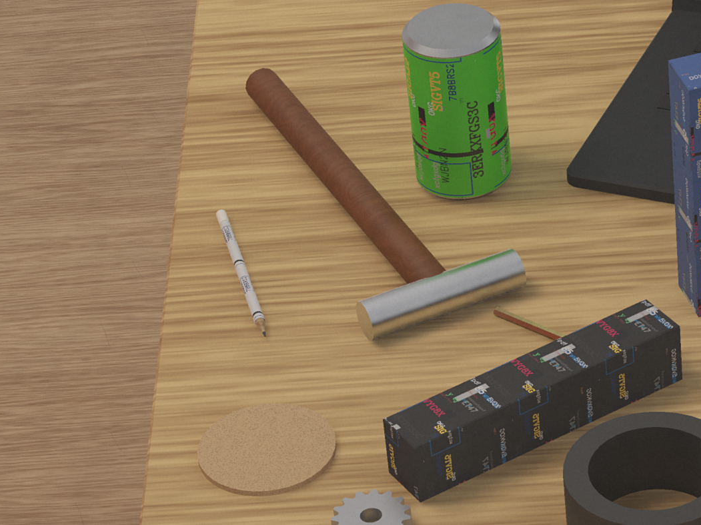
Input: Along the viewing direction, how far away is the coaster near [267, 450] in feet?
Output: It's about 6.6 ft away.
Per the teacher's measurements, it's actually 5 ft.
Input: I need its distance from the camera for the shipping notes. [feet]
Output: The camera is 5 ft from the coaster near [267, 450].
